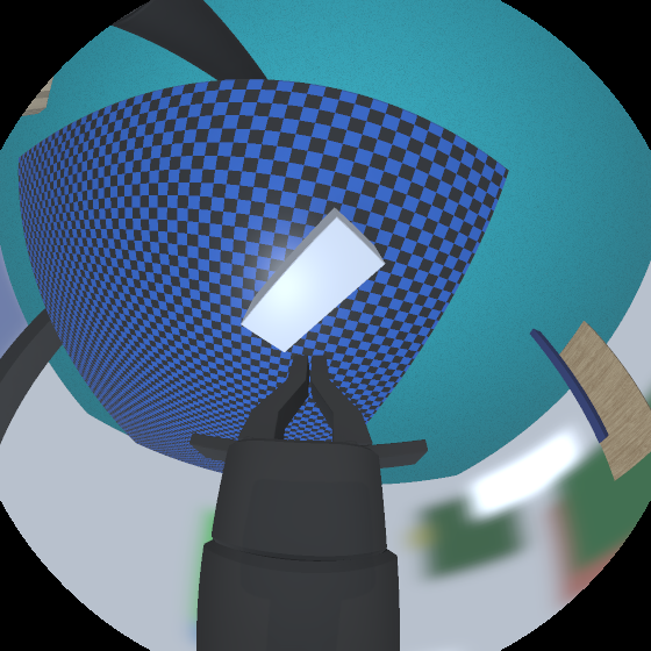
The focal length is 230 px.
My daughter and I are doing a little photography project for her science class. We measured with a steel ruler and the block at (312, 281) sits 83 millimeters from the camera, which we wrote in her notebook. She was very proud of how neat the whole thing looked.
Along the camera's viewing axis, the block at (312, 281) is 83 millimeters out.
